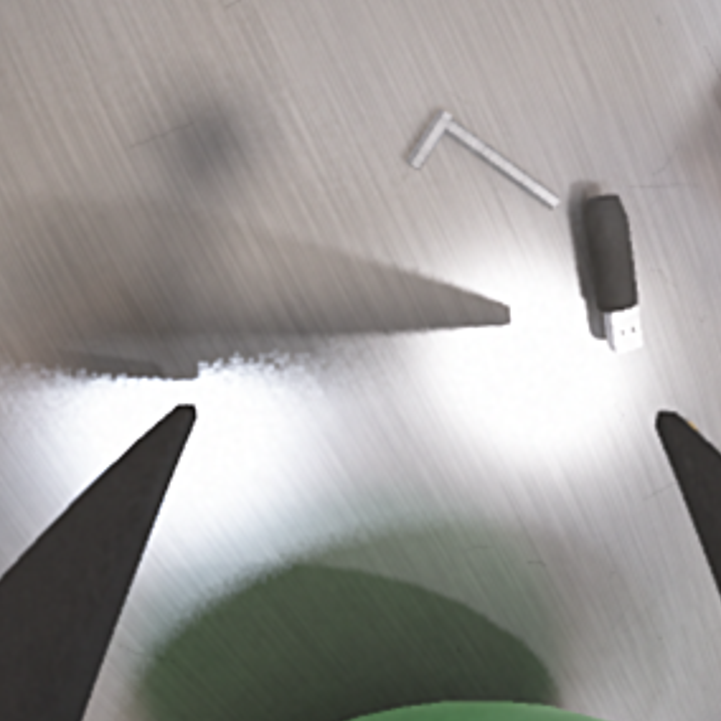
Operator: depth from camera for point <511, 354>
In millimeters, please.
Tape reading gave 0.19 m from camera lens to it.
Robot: 190
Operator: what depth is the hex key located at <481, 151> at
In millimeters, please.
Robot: 168
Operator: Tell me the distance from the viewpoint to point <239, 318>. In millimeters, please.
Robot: 173
